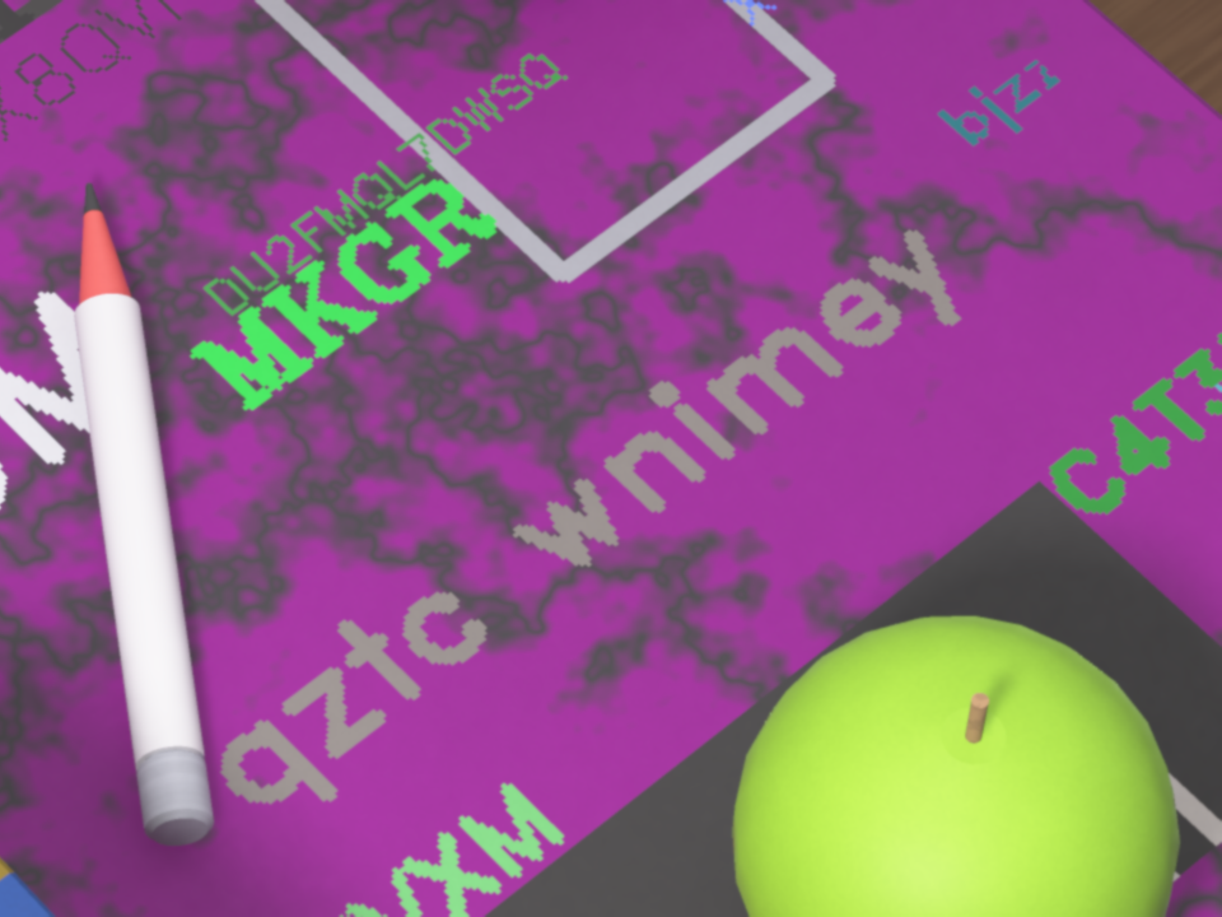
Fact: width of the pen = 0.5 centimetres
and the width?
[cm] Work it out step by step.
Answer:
Physical span = 0.5 cm, as given
So the width is 0.5 cm.
